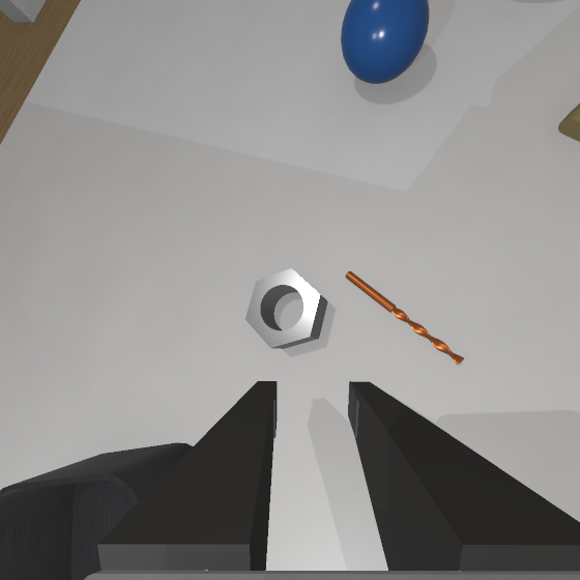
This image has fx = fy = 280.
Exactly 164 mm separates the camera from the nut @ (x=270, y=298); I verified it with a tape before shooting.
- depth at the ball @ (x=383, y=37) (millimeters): 147
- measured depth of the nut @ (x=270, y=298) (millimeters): 164
